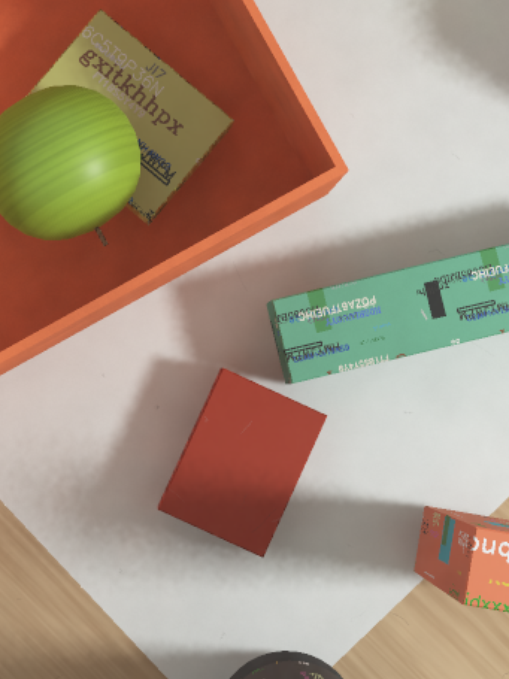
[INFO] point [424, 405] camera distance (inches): 43
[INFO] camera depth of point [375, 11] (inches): 43
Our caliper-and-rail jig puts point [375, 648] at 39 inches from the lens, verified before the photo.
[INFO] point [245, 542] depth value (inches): 38
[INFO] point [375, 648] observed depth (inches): 39
